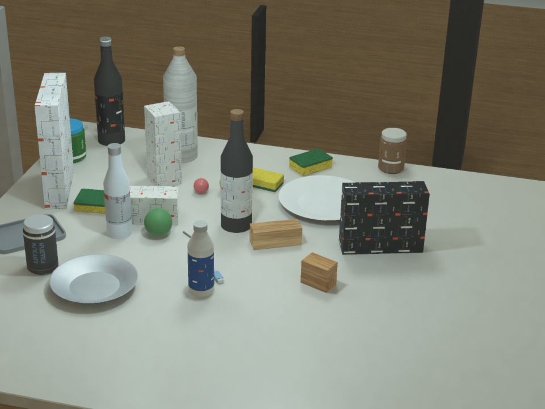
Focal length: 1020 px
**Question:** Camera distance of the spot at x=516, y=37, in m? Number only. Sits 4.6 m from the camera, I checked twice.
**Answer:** 4.6

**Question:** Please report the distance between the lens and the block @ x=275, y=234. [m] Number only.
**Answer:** 1.75

